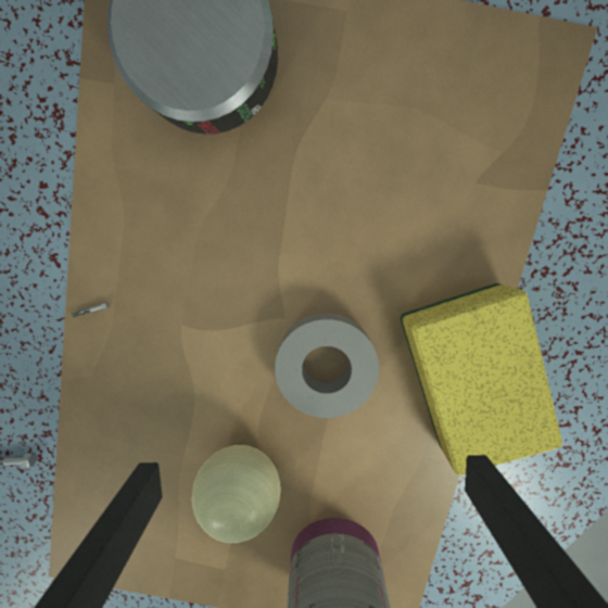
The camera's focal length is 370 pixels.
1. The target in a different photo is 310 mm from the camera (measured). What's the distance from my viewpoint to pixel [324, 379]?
around 256 mm
